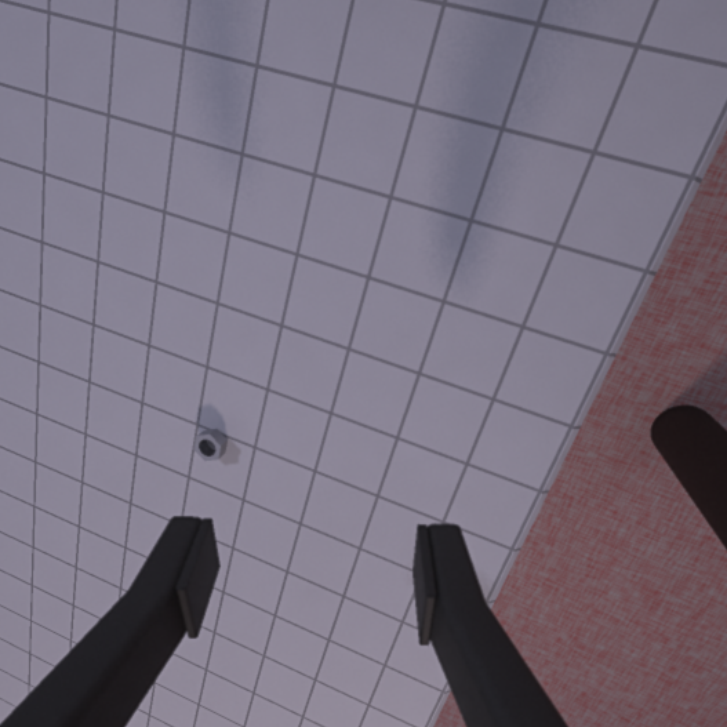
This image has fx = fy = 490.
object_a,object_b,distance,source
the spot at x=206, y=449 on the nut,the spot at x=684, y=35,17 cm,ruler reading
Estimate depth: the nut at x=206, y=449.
roughly 16.8 cm

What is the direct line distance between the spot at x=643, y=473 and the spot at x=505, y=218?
roughly 81.2 cm

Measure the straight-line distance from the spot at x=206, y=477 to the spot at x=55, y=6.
roughly 15 cm

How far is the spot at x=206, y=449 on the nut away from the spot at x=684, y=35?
17 cm

